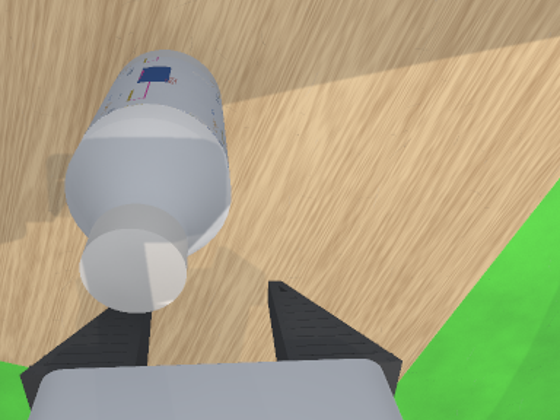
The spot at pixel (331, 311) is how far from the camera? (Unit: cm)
About 34.6 cm

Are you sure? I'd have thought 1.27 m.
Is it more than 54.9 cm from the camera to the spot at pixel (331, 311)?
No

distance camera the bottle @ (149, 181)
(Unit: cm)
About 14.2 cm

